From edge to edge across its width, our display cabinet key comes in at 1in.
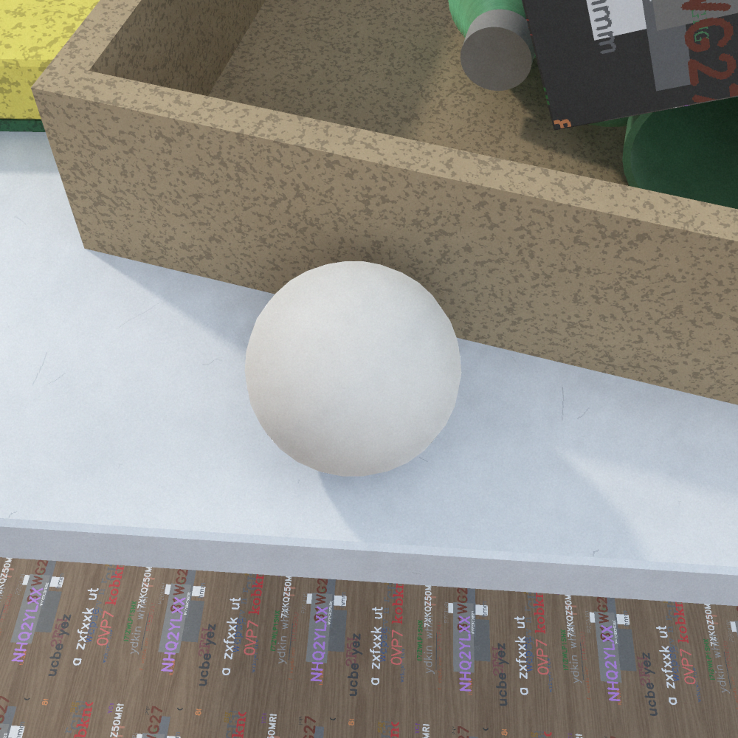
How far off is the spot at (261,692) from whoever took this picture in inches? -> Approx. 35.6in.
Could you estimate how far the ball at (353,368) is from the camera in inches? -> Approx. 9.4in.
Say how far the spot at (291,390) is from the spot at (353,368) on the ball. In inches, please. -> Approx. 0.7in.
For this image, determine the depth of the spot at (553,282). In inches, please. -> Approx. 11.2in.
